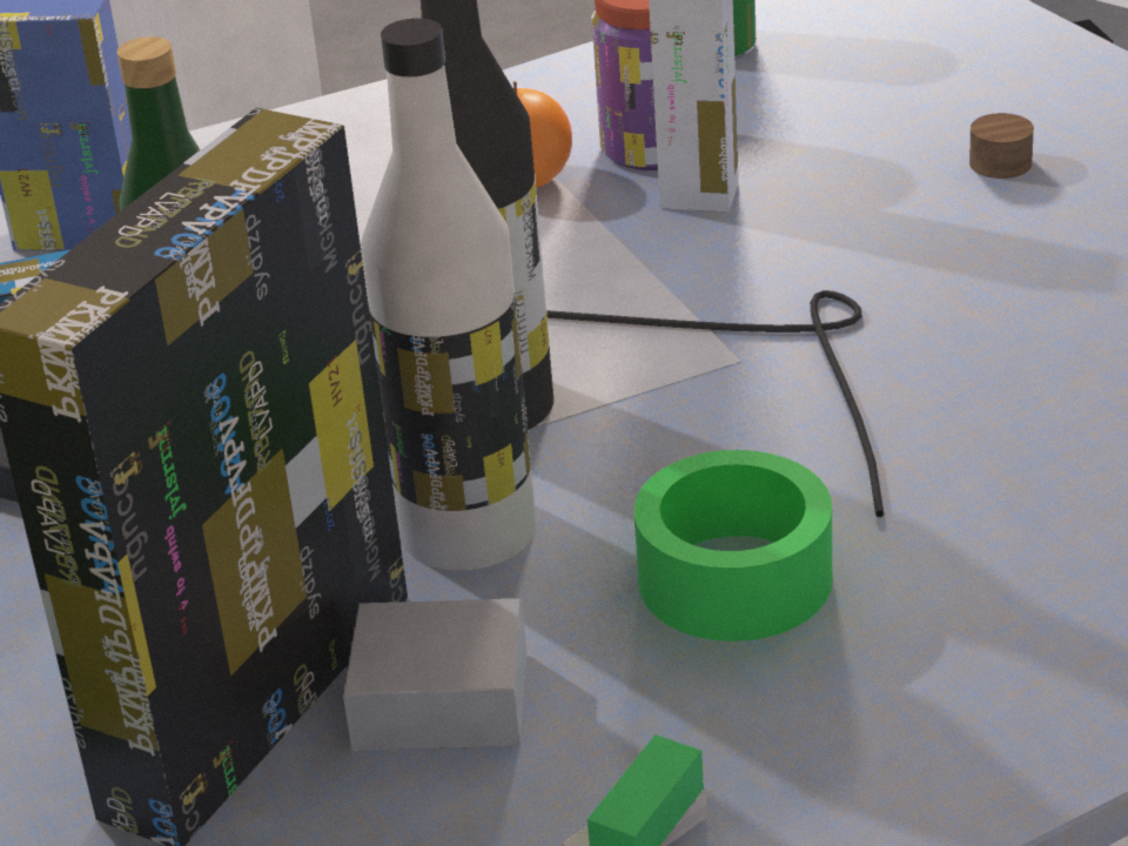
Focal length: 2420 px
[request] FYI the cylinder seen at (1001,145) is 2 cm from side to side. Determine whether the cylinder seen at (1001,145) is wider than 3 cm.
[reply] No
